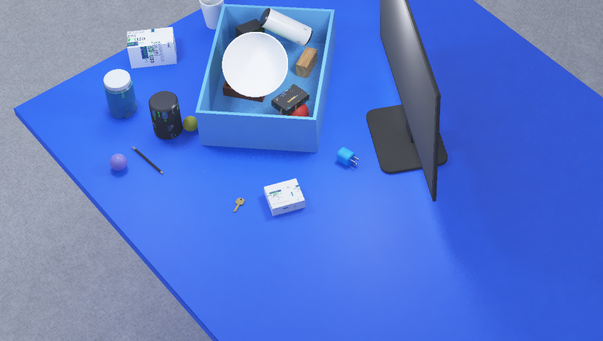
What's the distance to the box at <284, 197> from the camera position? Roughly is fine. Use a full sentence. The distance from the camera to the box at <284, 197> is 315 centimetres.
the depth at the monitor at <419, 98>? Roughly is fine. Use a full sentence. The range from the camera to the monitor at <419, 98> is 298 centimetres.
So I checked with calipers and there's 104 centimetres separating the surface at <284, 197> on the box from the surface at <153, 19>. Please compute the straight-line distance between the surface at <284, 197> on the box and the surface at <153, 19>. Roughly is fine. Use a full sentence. Taking depth into account, the surface at <284, 197> on the box and the surface at <153, 19> are 104 centimetres apart.
